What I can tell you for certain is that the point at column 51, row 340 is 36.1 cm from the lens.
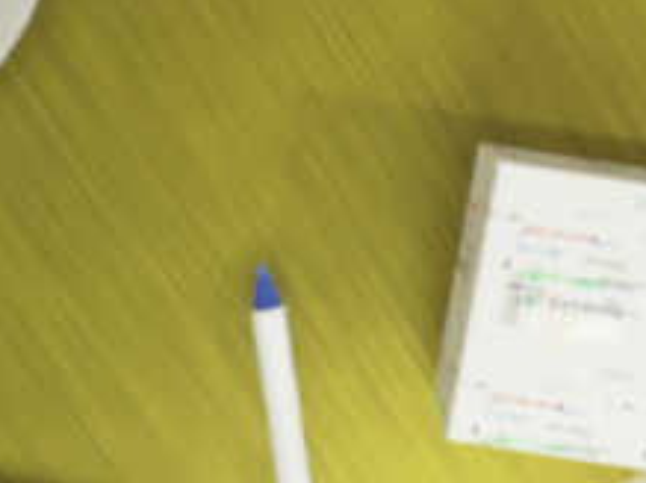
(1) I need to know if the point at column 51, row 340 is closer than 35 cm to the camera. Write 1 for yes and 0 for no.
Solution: 0
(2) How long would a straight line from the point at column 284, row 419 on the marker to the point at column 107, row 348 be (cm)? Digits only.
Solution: 7.1
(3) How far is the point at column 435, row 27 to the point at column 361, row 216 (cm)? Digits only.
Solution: 7.2
